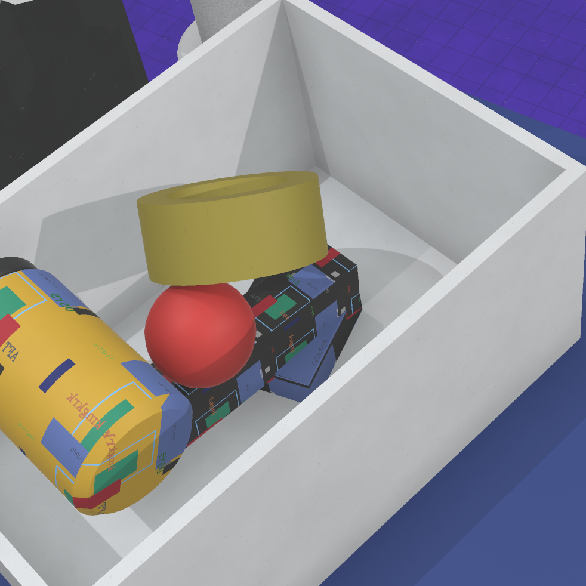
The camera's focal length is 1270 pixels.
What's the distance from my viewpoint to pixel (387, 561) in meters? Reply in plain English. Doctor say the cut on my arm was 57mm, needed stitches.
That's 0.78 m.

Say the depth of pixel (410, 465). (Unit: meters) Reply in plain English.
About 0.774 m.

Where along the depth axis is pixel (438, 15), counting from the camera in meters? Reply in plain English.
Estimated at 2.08 m.

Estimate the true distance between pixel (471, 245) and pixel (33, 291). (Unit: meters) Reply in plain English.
I'd say 0.307 m.

